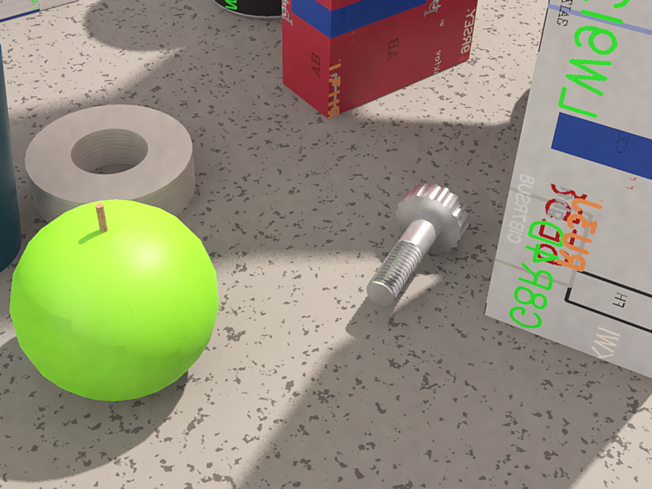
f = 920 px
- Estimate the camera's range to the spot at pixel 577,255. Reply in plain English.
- It's about 310 millimeters away.
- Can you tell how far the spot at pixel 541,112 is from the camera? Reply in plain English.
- Approximately 284 millimeters.
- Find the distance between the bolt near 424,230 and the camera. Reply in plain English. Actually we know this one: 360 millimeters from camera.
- That's 360 millimeters.
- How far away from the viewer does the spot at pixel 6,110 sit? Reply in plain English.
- That's 334 millimeters.
